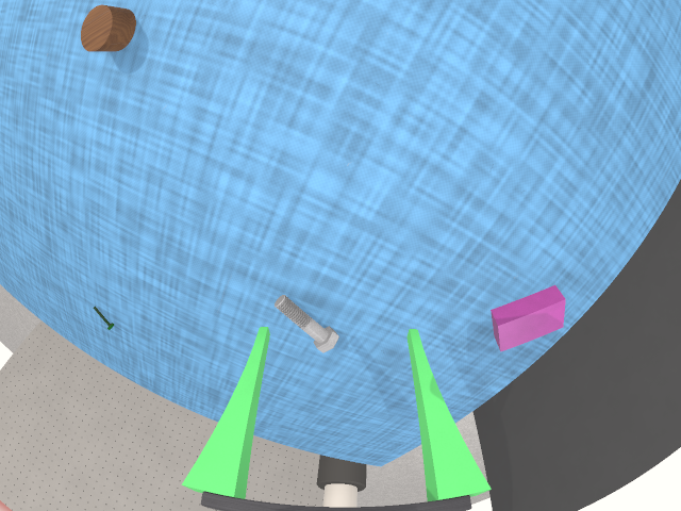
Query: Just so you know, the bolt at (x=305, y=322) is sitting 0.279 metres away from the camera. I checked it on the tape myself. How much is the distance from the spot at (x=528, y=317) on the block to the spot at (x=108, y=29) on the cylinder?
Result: 0.442 metres
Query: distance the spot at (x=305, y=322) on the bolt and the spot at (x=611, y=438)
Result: 0.644 metres
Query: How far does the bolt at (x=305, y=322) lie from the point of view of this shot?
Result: 0.279 metres
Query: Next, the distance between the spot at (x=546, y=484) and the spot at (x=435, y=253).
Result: 0.652 metres
